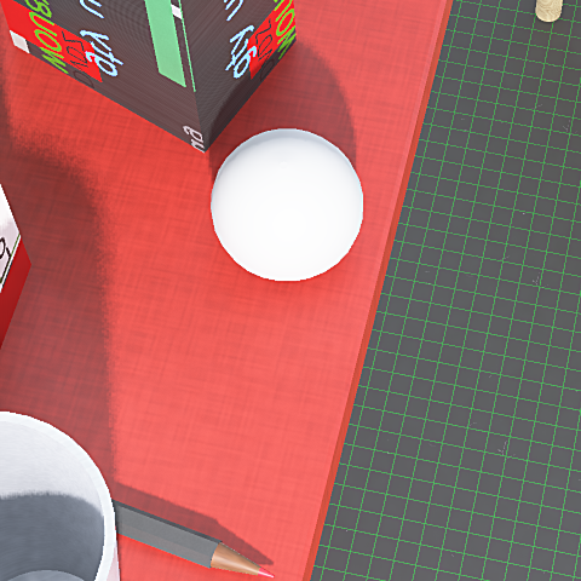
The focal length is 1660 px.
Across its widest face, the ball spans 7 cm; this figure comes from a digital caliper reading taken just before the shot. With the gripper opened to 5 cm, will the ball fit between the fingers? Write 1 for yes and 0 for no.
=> 0
